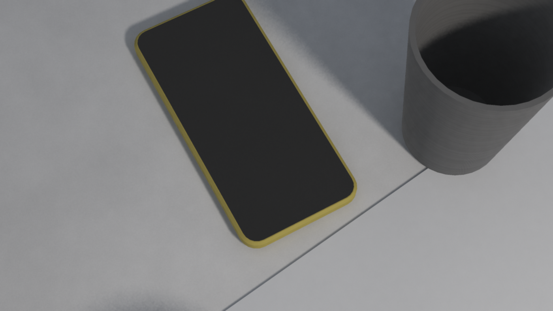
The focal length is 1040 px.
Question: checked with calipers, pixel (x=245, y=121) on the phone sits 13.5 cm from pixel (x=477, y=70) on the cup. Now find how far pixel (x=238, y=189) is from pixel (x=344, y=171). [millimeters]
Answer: 60

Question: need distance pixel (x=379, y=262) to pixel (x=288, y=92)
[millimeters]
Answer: 111

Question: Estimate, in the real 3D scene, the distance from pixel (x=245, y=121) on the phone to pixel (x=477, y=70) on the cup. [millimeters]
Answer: 135

